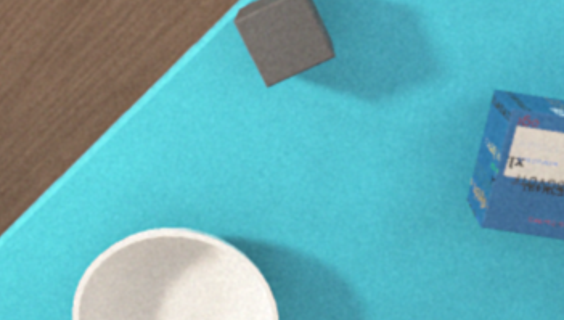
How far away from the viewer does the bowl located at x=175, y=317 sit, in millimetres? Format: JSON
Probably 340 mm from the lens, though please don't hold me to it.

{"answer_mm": 429}

